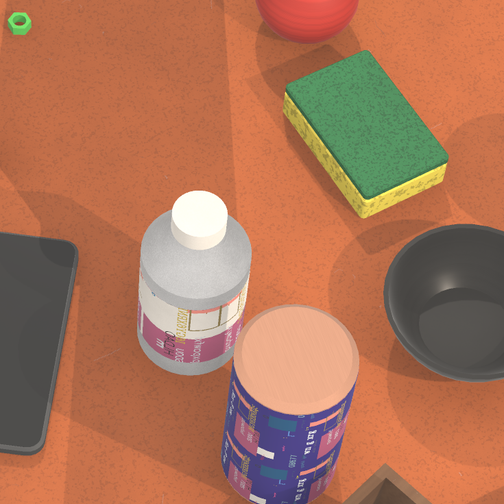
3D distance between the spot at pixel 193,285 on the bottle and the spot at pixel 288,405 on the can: 104mm
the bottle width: 60mm
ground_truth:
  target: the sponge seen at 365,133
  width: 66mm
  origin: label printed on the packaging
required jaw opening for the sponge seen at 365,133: 66mm
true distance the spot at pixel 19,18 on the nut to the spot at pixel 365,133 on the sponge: 237mm
